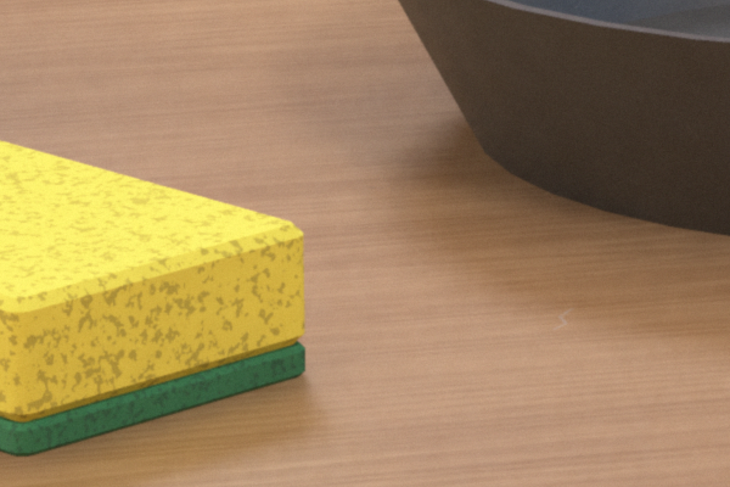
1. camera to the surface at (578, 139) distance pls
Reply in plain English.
Around 1224 millimeters.
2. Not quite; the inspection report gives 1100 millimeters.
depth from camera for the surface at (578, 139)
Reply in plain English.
I'll go with the given 1100 millimeters.
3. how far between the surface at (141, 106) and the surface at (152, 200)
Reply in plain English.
Straight line: 157 millimeters.
